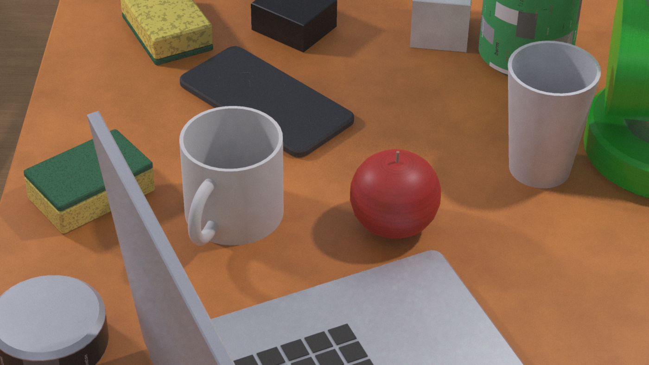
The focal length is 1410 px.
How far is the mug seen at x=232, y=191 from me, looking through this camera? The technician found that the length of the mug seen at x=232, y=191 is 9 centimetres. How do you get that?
True span = 9.0 cm (from the question)
Edge pixels: (230, 106), (233, 244)
Span in pixels = √((233 − 230)² + (244 − 106)²) = 138 px
Depth = focal length × true span / span in pixels = 1410 × 9.0 / 138 = 92.0 cm
